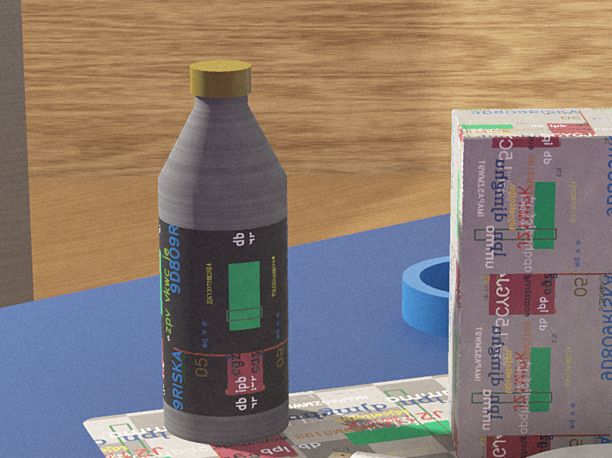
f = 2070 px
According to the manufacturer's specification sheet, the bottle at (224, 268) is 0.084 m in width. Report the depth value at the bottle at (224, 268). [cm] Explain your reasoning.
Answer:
Actual size ~ 8.4 cm, as given
Opposite edges: (160, 253), (287, 251)
Size in the image = sqrt((287 - 160)**2 + (253 - 251)**2) = 127 px
Distance from the camera = focal length * actual size / size in the image = 2070 * 8.4 / 127 = 136.9 cm
